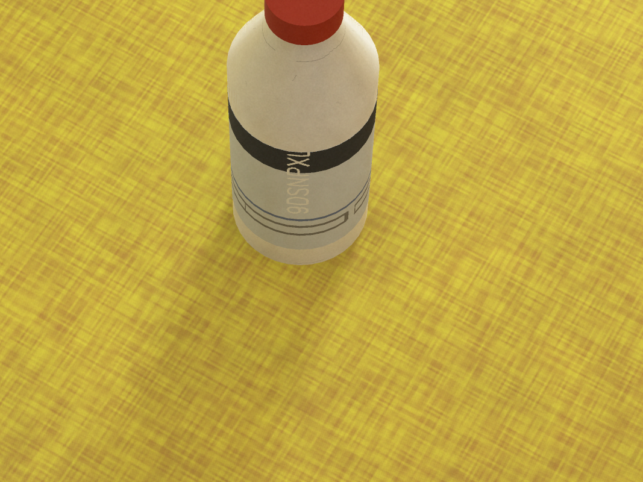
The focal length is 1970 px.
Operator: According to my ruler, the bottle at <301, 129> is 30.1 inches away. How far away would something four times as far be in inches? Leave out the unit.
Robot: 120.4
